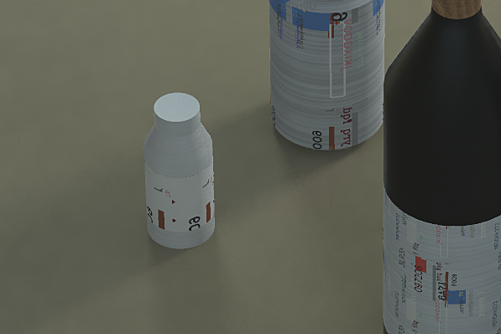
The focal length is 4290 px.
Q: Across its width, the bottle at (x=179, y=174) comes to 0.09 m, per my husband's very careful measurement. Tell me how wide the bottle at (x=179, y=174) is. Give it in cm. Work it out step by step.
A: Actual size ≈ 9.0 cm (your figure)
So the width is 9.0 cm.
